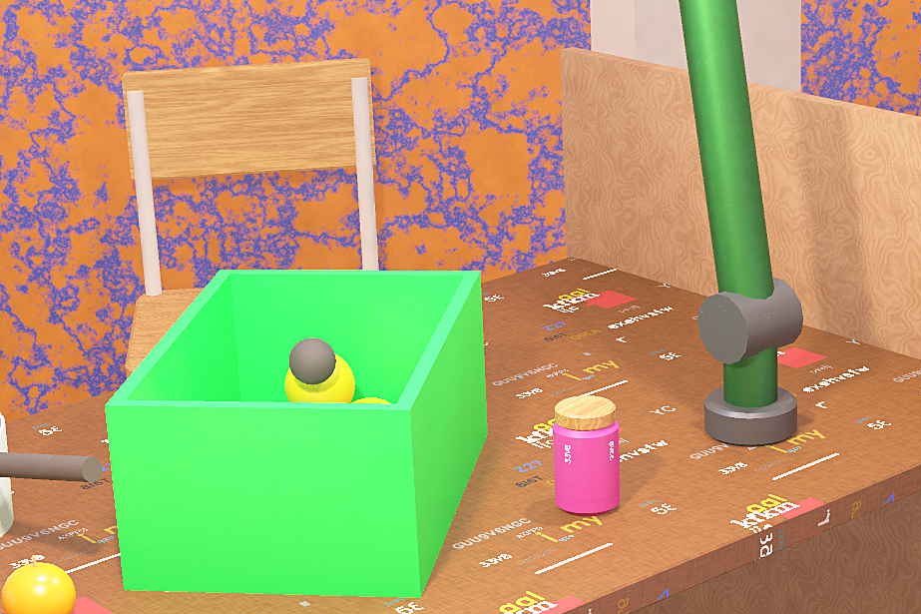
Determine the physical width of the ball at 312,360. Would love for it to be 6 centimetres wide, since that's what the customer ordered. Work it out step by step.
Distance ≈ 218.5 cm
Edges: (288, 360), (335, 360)
Apparent size = 335 − 288 = 47 px
Focal length ≈ 2350 px
True size = distance × apparent size / focal length = 218.5 × 47 / 2350 = 4.4 cm
